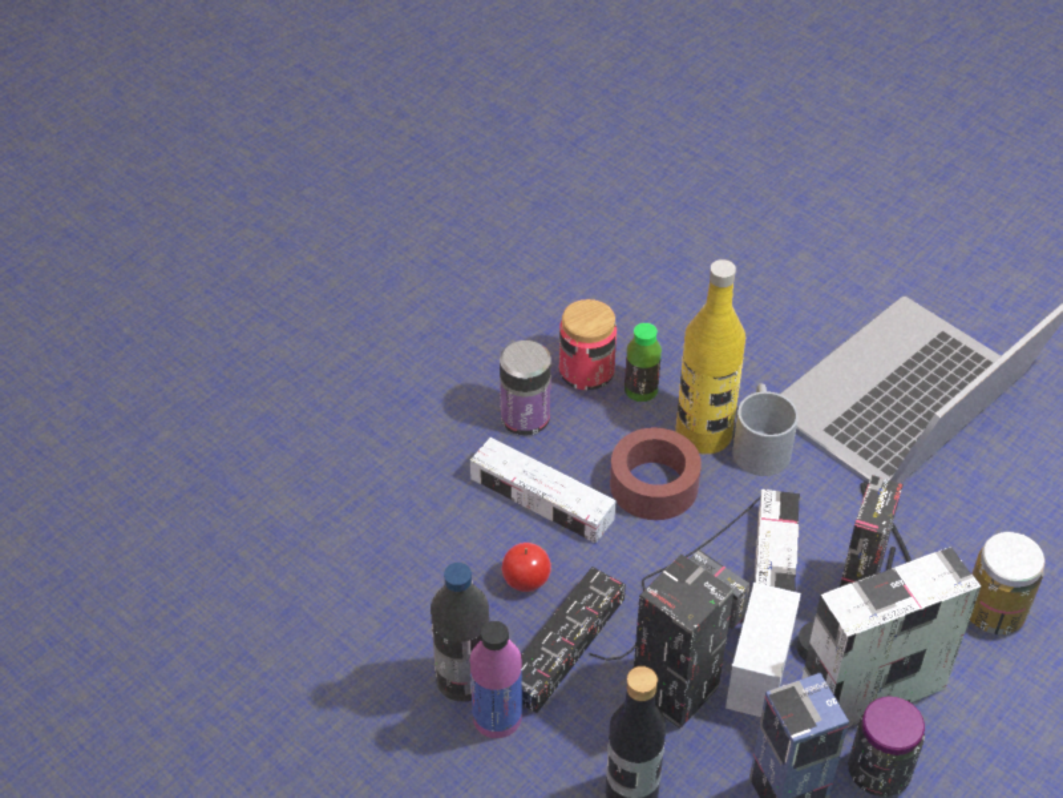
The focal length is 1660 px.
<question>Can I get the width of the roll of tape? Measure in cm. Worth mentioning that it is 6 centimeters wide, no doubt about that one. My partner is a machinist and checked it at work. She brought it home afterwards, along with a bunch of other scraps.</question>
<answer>6</answer>
